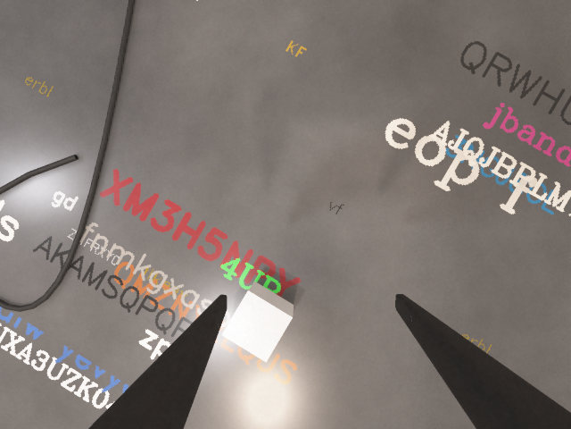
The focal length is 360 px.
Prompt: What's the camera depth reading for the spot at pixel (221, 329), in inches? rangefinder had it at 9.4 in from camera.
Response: 9.4 in

